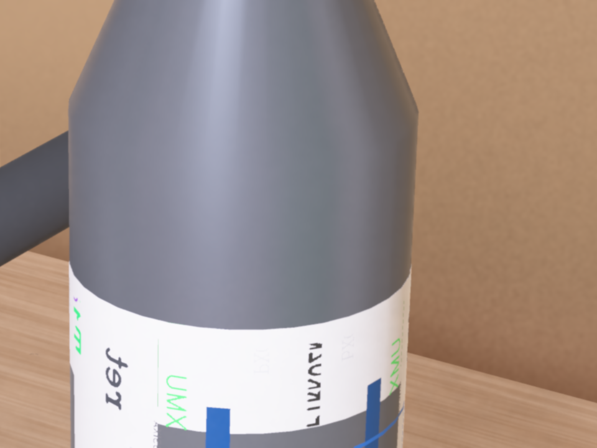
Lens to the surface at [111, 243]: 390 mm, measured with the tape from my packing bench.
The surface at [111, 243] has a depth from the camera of 390 mm.
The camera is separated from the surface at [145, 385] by 394 mm.
